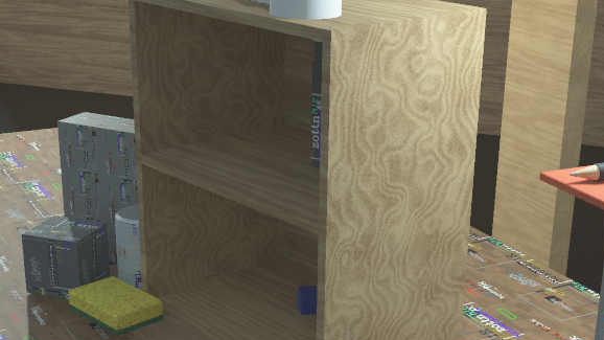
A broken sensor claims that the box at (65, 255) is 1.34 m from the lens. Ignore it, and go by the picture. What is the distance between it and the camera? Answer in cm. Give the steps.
Actual size ~ 11.0 cm
Endpoints: (24, 259), (107, 254)
Size in pixels = sqrt((107 - 24)**2 + (259 - 254)**2) = 83 px
Focal length ~ 1040 px
Distance from the camera = focal length * actual size / size in pixels = 1040 * 11.0 / 83 = 137.8 cm
